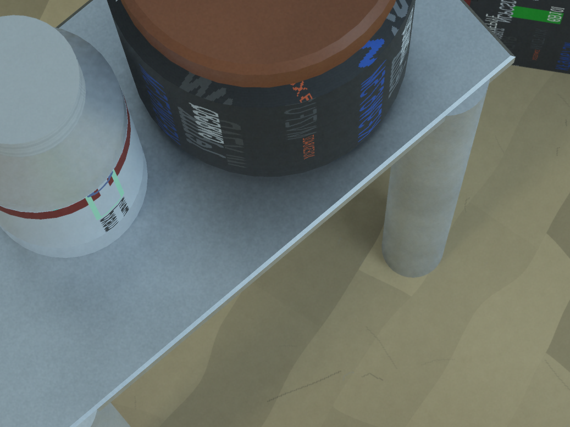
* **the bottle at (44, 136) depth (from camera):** 19.6 inches.
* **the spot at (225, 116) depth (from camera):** 20.9 inches.
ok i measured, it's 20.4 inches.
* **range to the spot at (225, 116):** 20.4 inches.
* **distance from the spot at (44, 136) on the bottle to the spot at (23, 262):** 4 inches.
